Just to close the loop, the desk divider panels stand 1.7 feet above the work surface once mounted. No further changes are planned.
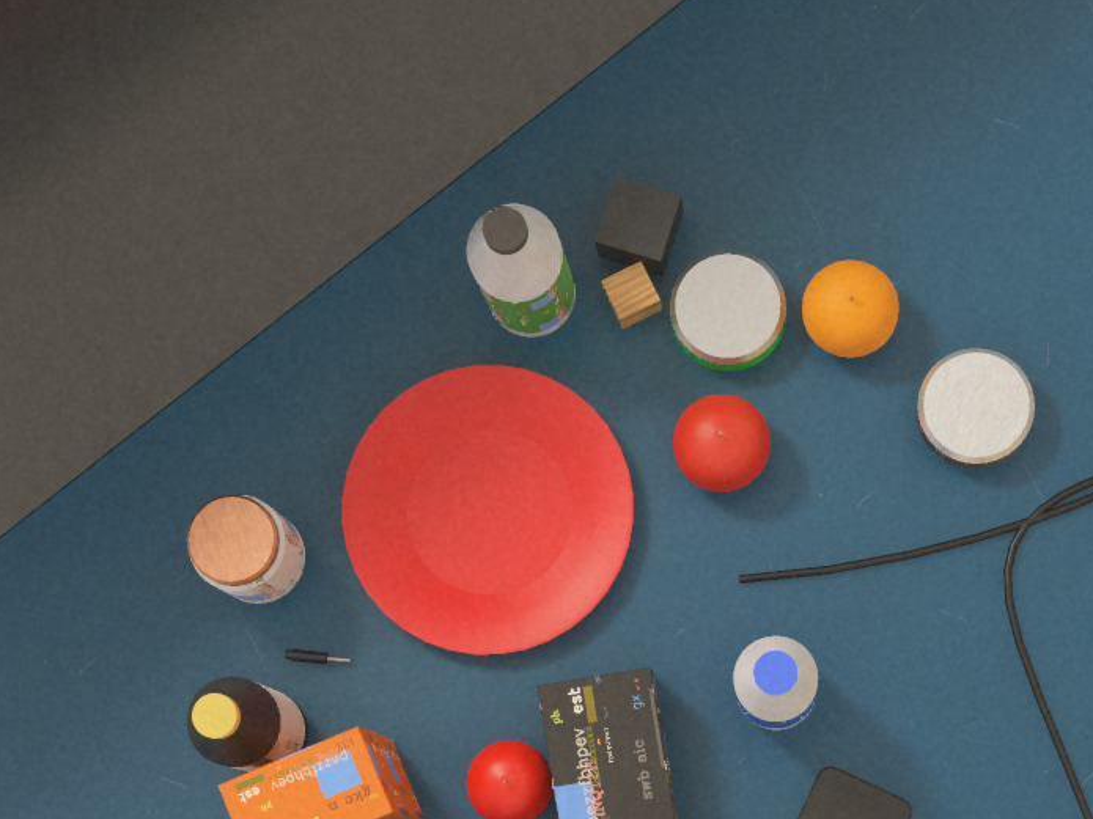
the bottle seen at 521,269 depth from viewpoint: 6.3 feet
